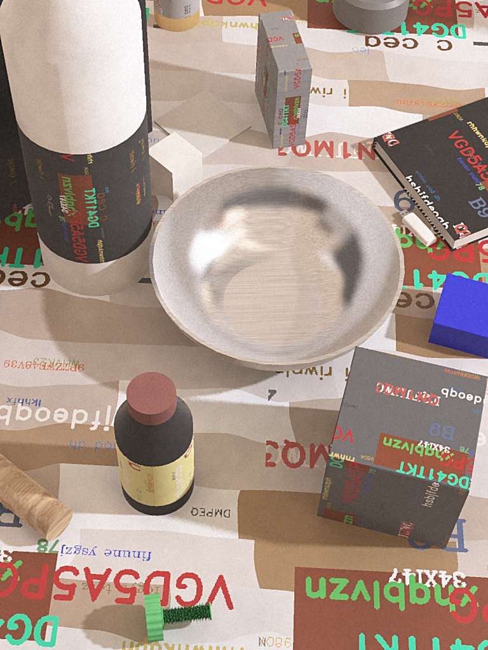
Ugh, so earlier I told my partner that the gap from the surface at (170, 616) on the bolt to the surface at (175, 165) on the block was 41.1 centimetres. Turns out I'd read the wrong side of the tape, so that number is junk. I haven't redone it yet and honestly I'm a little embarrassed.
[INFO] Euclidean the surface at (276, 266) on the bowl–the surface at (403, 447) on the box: 23 centimetres.
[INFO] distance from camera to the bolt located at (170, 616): 69.4 centimetres.
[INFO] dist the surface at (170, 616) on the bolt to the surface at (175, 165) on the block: 36.6 centimetres.
